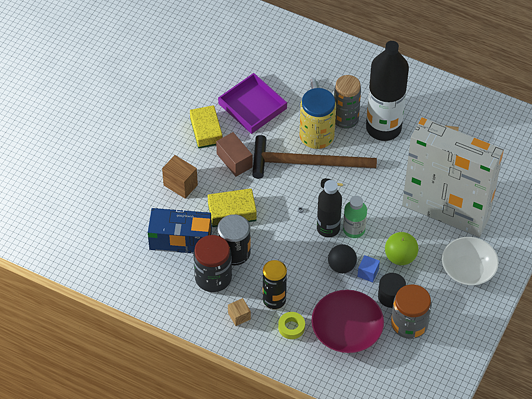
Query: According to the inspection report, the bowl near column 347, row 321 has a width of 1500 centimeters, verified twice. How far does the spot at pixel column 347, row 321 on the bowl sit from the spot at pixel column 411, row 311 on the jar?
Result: around 17 centimeters
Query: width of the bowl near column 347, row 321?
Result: 1500 centimeters can't be right. It looks like about 16 centimeters.
